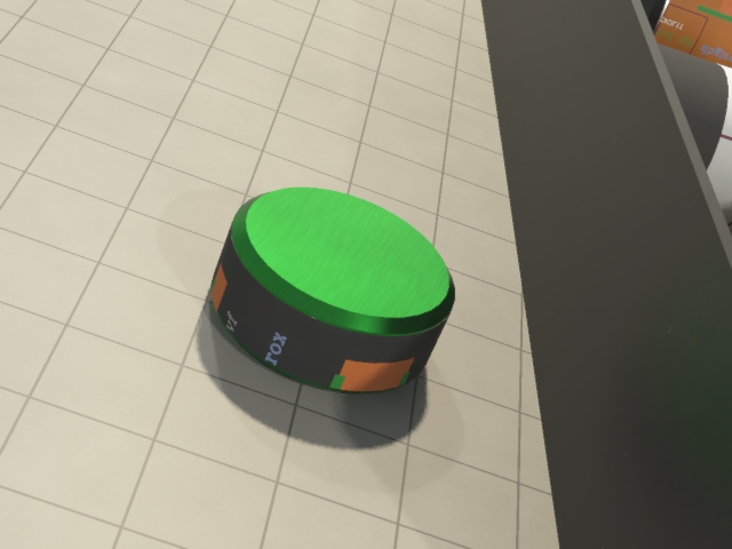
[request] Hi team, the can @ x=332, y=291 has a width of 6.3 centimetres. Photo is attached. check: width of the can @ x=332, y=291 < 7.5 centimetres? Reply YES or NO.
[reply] YES
